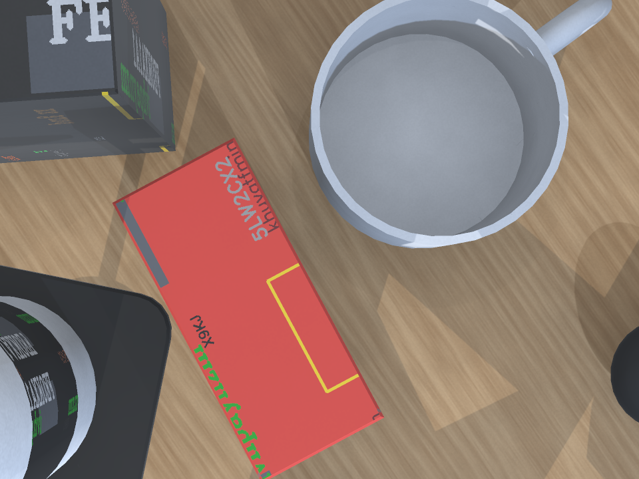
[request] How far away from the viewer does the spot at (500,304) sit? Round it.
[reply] Approximately 0.61 m
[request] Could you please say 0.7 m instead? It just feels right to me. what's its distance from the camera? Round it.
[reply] Approximately 0.61 m
